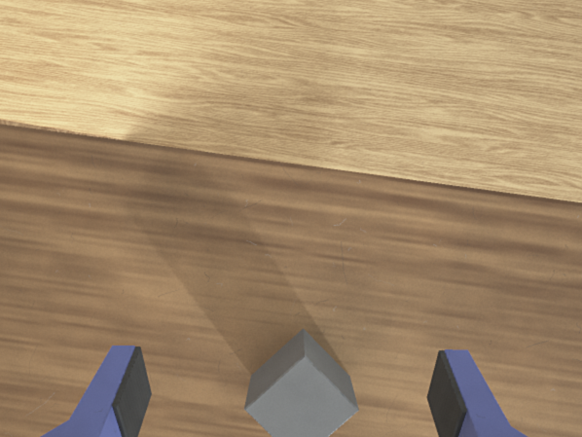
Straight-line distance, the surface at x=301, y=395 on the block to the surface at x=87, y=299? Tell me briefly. It's about 12.1 cm.
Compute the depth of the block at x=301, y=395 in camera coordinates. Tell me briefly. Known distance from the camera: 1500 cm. It looks closer to 19.6 cm, so I'd double-check that 1500 cm.
